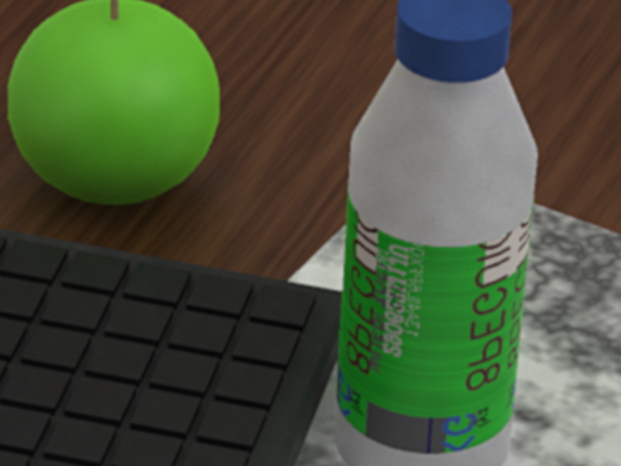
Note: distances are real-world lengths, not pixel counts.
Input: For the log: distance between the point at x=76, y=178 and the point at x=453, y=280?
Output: about 16.8 cm
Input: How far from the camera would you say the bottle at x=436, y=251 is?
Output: about 90.2 cm
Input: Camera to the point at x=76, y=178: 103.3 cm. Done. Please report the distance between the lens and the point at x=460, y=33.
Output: about 87.8 cm
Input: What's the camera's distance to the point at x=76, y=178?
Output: 103.3 cm
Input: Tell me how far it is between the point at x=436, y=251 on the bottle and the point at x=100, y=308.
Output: about 12.8 cm
